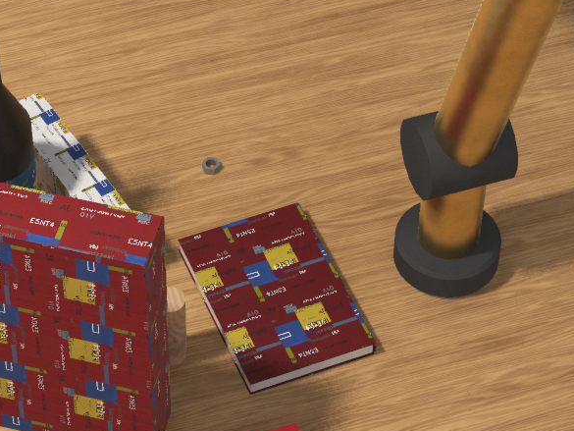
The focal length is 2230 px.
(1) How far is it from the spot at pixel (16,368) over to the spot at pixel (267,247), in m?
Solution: 0.31m
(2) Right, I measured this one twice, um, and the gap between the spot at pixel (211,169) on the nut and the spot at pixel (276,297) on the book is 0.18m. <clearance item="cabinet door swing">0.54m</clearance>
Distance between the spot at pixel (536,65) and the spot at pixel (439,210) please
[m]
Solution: 0.33m
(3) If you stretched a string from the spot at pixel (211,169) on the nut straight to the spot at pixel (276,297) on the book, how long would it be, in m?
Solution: 0.18m
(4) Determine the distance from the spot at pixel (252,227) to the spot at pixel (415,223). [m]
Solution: 0.16m
